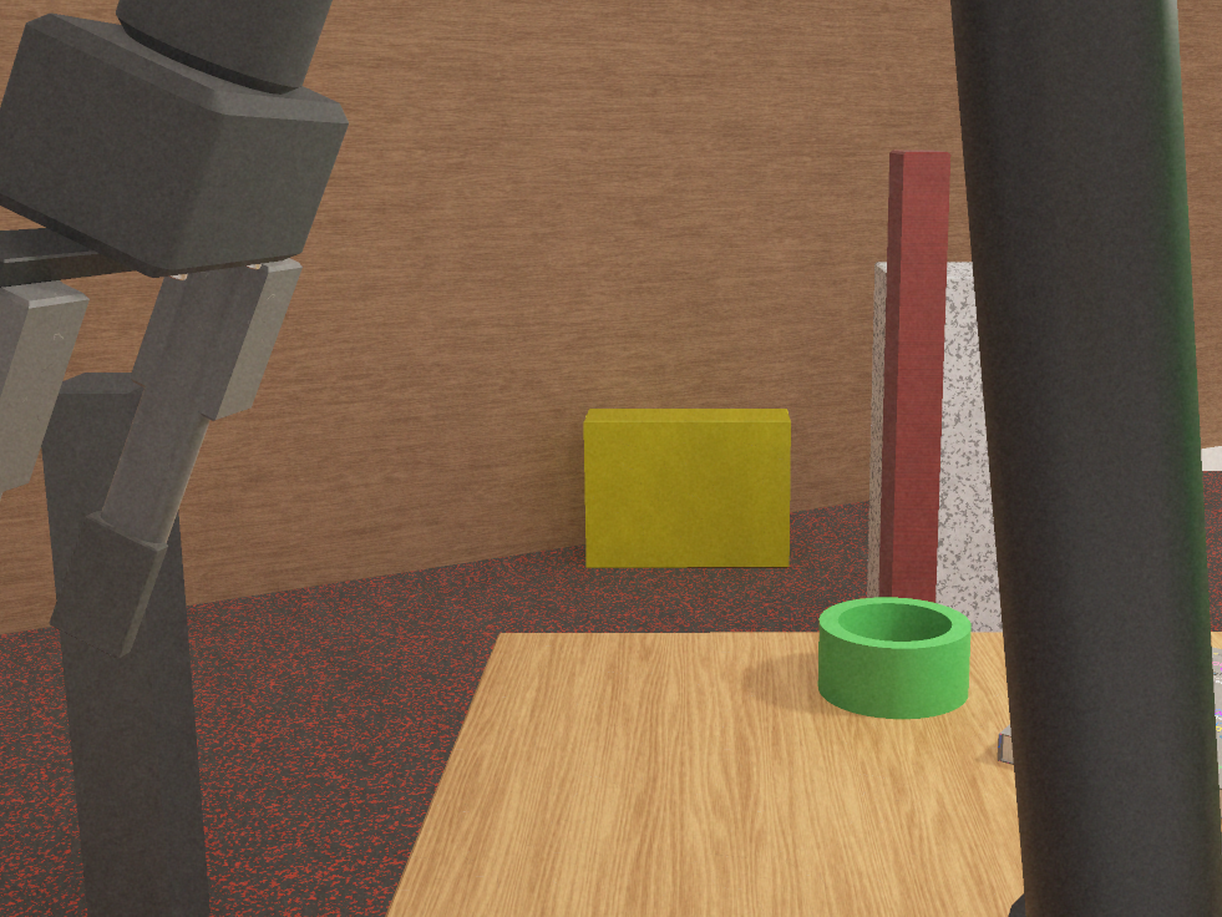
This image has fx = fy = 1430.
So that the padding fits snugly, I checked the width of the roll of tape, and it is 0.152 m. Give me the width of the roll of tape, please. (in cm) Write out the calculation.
Real span ≈ 15.2 cm (from the question)
There's nothing to calculate: the width is 15.2 cm.
